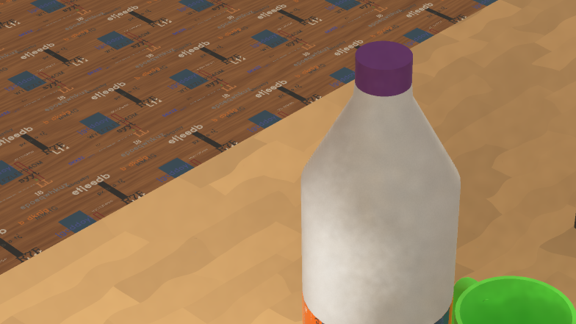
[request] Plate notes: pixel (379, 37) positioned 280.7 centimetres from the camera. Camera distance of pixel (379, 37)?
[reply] 280.7 centimetres
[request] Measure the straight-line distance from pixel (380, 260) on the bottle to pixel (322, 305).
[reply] 5.5 centimetres
